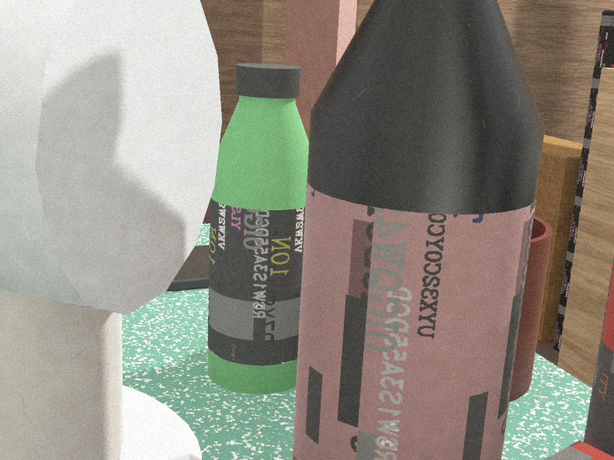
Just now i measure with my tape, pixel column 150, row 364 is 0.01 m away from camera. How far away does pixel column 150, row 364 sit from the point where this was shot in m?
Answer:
About 0.4 m, going by the photo. Is 0.01 m a typo?
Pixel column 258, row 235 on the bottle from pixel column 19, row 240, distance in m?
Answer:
Roughly 0.183 m
